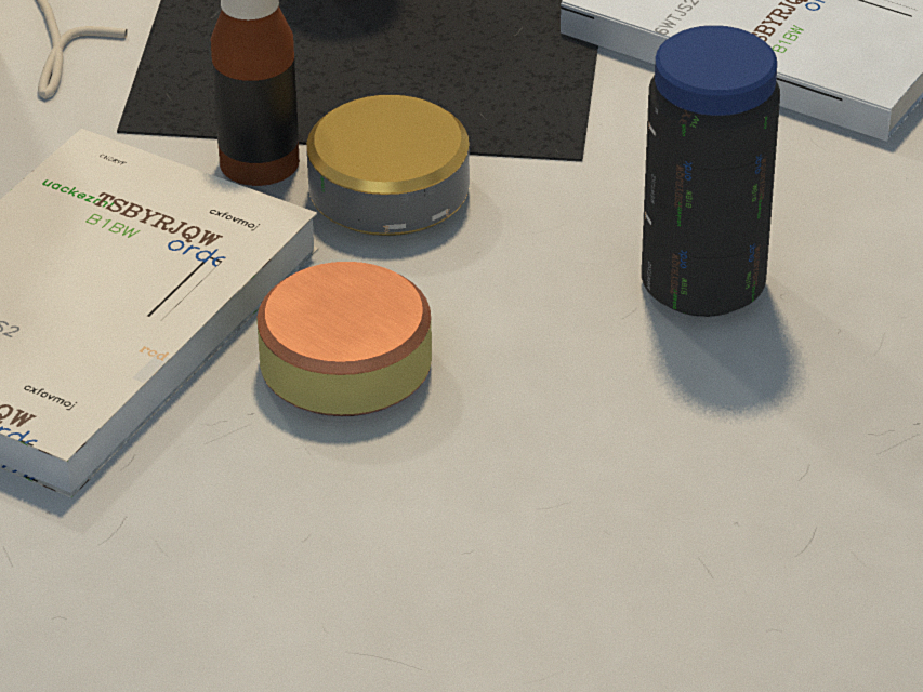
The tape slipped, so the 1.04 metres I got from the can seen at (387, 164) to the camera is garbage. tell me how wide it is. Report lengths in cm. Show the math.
Depth ≈ 157.2 cm
Endpoints: (307, 165), (469, 165)
Size in pixels = 469 - 307 = 162 px
Focal length ≈ 3030 px
True size = depth · size in pixels / focal length = 157.2 · 162 / 3030 = 8.4 cm
